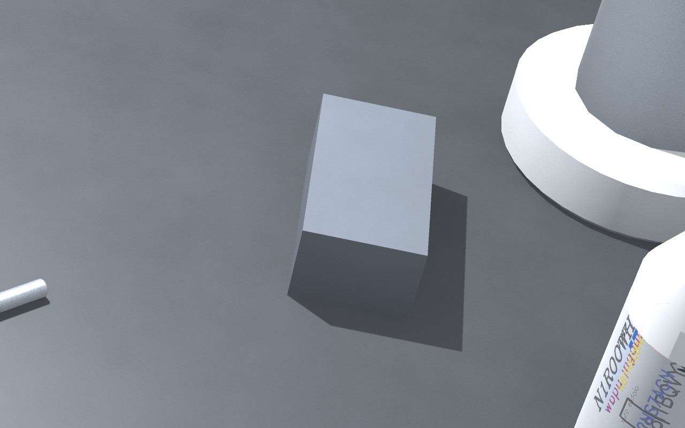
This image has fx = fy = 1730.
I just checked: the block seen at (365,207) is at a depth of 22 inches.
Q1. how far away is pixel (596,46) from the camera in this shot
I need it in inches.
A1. 24.5 inches

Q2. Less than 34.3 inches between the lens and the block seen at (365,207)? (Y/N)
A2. Y

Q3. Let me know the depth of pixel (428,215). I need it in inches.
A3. 22.1 inches

